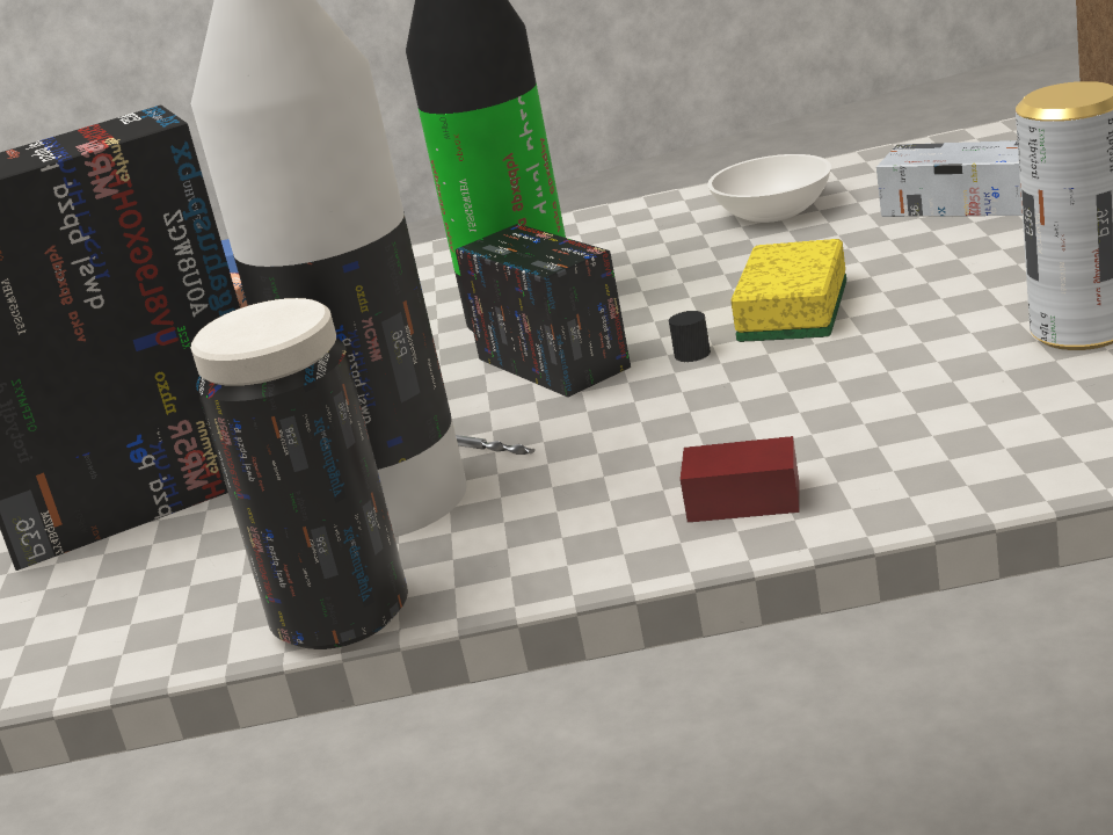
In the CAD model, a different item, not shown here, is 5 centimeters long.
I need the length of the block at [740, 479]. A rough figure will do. 6 centimeters
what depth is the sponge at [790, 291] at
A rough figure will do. 95 centimeters
